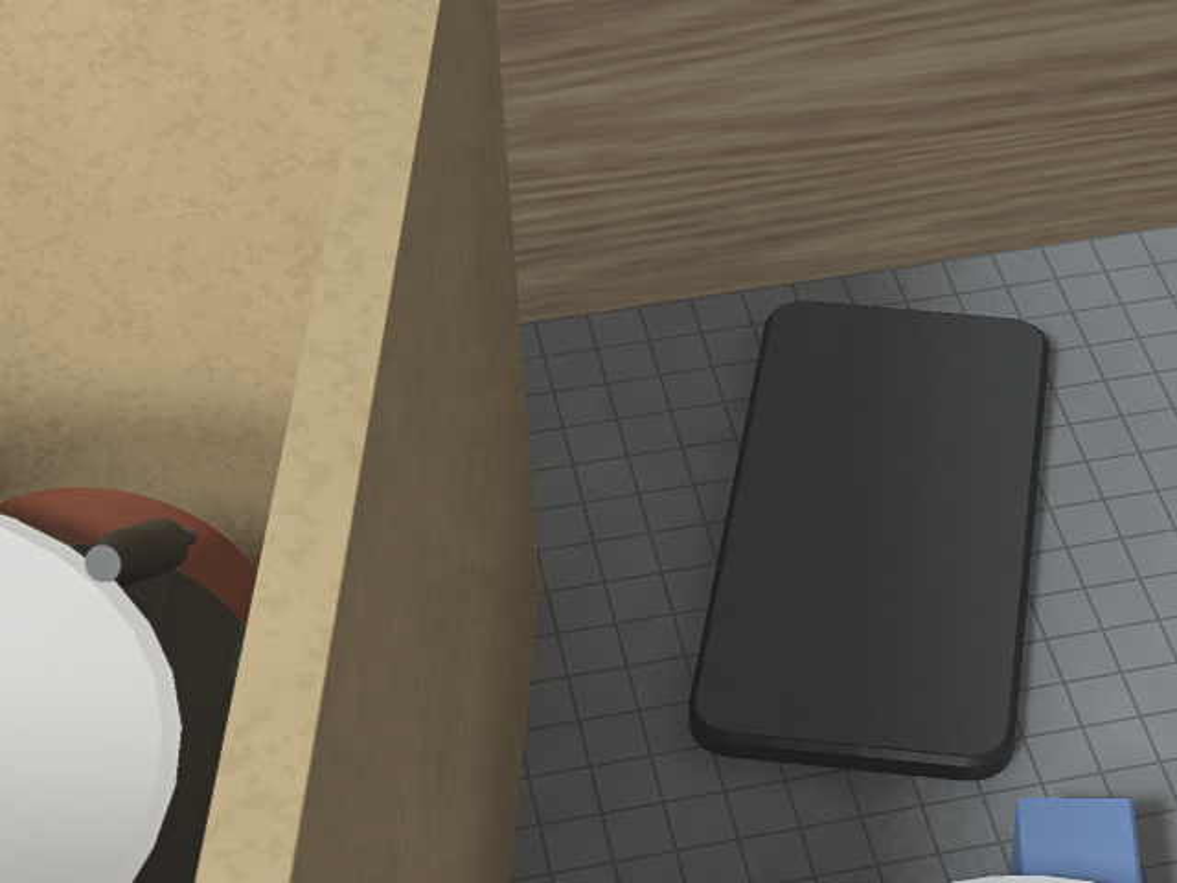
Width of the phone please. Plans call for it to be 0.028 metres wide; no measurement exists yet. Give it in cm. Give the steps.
Distance ≈ 68.9 cm
Opposite edges: (725, 525), (1031, 553)
Size in pixels = sqrt((1031 - 725)^2 + (553 - 525)^2) = 307 px
Focal length ≈ 2860 px
True size = distance * size in pixels / focal length = 68.9 * 307 / 2860 = 7.4 cm
